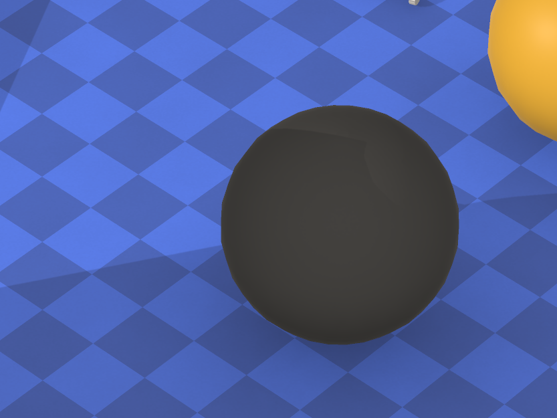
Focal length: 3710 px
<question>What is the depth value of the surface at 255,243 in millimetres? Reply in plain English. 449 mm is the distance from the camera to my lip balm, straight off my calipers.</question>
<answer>It's roughly 1013 mm from the lens.</answer>
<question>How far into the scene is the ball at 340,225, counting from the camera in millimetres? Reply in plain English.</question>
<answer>That's 1003 mm.</answer>
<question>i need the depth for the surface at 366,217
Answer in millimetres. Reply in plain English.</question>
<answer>1004 mm.</answer>
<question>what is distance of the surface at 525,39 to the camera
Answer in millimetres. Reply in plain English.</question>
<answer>1080 mm or so.</answer>
